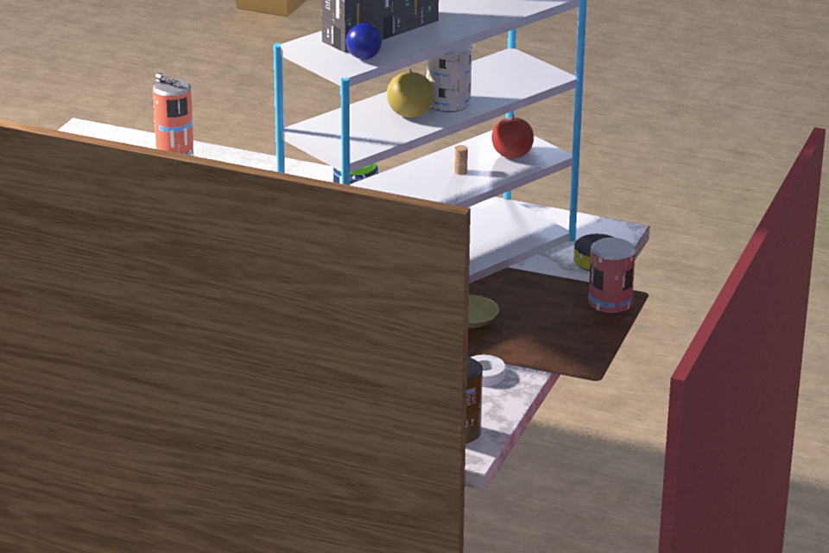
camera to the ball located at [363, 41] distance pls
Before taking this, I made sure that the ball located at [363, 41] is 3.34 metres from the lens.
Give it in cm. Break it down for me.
Distance from the camera = 334.0 cm (your figure)
No estimate is needed, so the answer is 334.0 cm.
